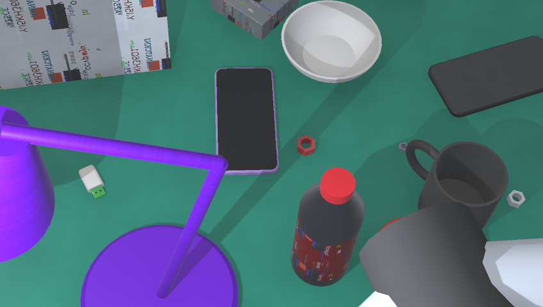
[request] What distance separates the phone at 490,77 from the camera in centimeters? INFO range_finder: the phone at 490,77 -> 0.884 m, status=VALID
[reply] 88.4 cm
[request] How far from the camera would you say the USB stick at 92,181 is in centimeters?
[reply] 79.6 cm
